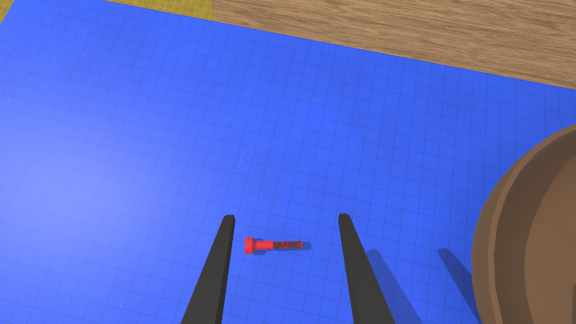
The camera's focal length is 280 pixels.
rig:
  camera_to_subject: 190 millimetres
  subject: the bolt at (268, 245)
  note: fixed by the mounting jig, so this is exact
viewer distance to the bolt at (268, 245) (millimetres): 190
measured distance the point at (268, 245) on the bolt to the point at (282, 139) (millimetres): 80
